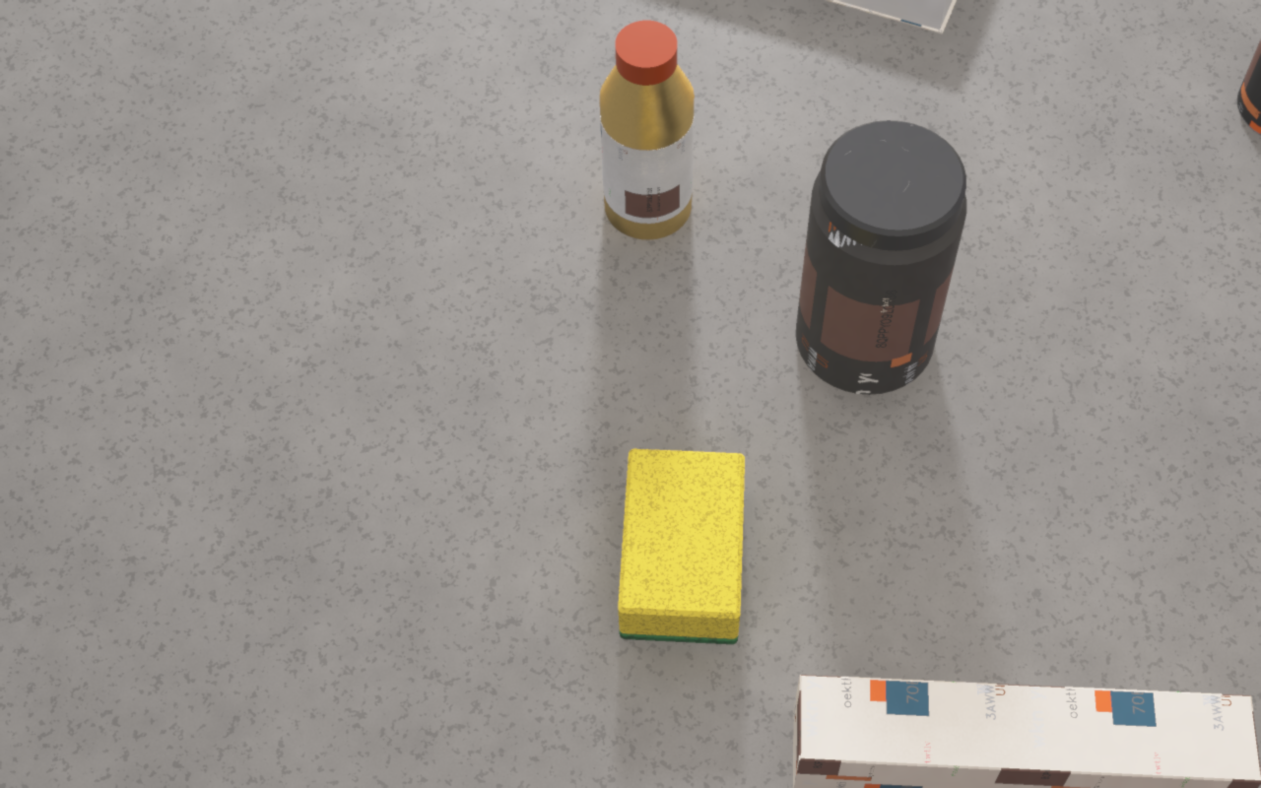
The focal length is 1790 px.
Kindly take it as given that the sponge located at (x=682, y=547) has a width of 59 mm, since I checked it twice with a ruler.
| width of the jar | 75 mm |
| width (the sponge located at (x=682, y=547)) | 59 mm |
